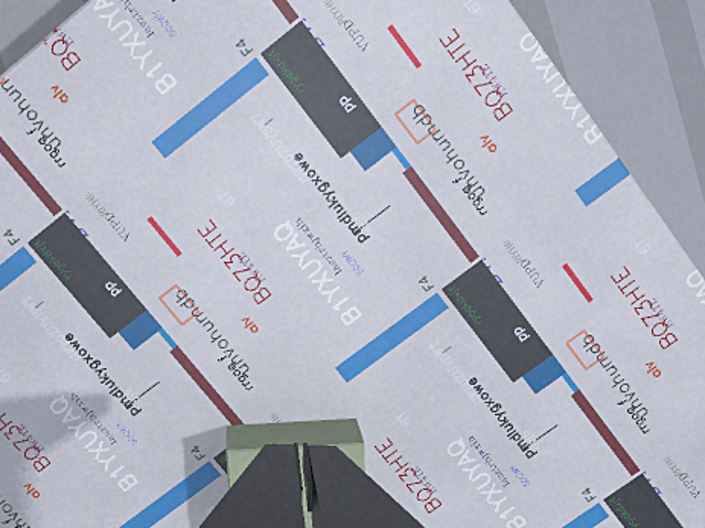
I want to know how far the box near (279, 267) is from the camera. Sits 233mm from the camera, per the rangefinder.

233mm.

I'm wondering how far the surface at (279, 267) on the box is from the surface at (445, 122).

54mm.

